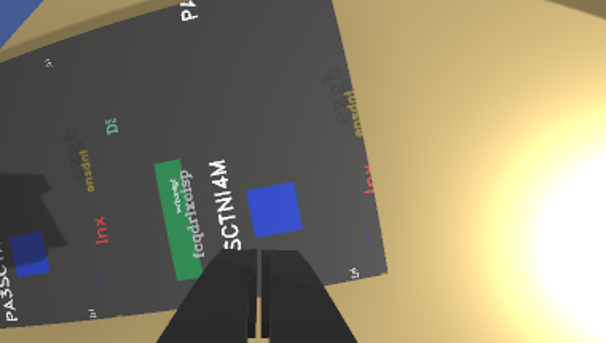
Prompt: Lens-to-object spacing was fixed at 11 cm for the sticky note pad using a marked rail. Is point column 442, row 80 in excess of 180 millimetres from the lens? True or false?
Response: True.

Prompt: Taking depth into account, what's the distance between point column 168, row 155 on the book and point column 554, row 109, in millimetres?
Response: 194

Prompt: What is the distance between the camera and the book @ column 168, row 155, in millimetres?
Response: 207

